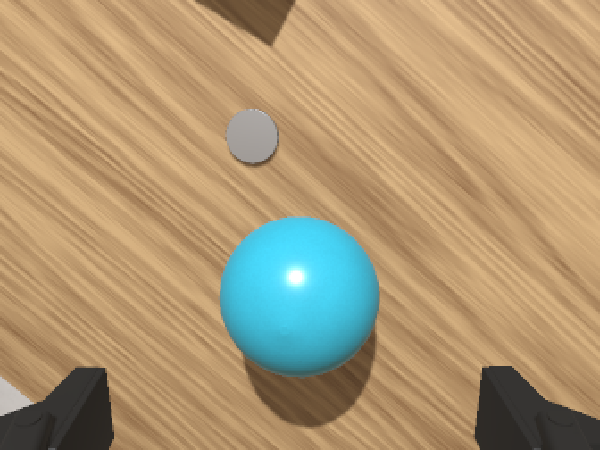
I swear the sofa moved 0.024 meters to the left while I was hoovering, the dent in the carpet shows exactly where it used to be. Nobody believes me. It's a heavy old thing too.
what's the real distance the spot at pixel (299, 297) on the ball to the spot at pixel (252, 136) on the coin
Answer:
0.072 meters
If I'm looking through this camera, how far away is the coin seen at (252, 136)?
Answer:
0.212 meters
